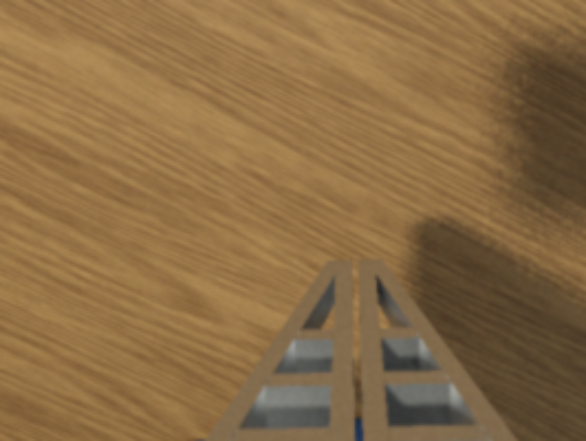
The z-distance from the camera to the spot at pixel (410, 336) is 5 inches.
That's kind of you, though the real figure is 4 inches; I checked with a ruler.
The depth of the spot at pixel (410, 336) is 4 inches.
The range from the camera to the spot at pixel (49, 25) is 8 inches.
